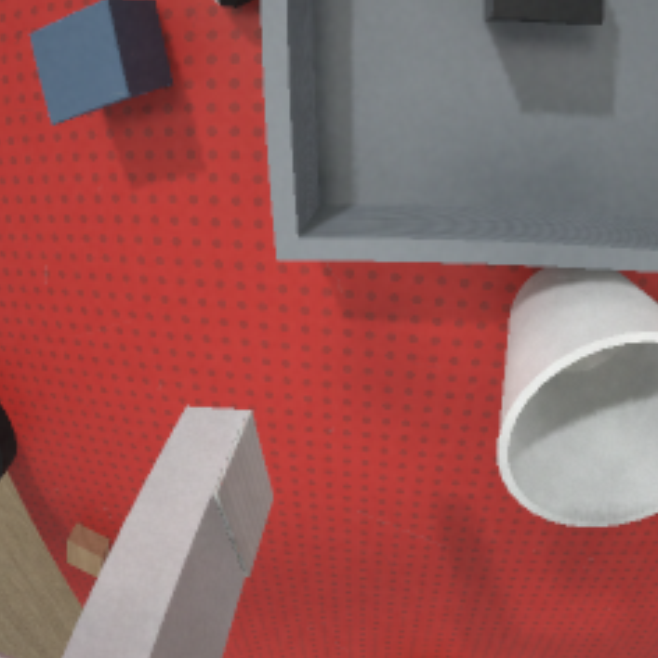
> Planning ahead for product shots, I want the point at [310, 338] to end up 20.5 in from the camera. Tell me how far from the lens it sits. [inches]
Approx. 9.3 in.
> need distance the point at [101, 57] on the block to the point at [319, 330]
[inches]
Approx. 5.3 in.
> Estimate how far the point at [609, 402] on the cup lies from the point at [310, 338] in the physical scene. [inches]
Approx. 4.9 in.
